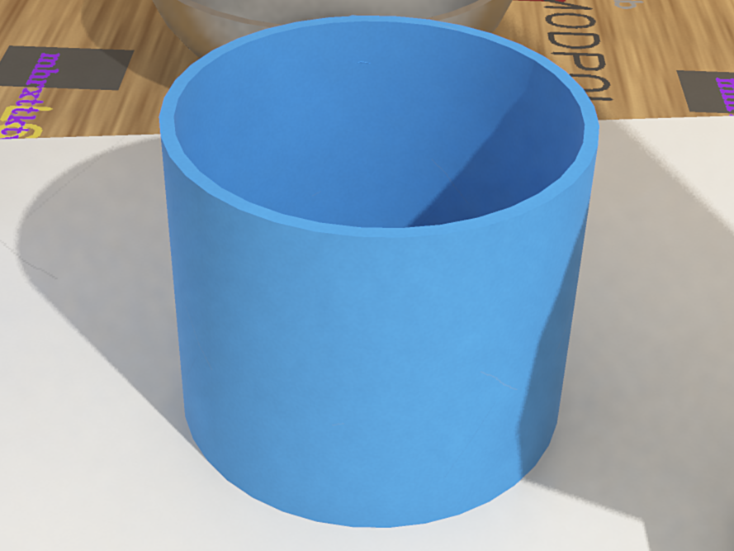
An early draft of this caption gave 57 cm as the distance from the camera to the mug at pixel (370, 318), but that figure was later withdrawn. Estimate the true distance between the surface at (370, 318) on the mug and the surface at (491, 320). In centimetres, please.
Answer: 2.5 centimetres
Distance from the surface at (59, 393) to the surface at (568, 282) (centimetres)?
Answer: 12.7 centimetres
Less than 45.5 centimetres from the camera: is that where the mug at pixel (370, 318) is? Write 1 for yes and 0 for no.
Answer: 1
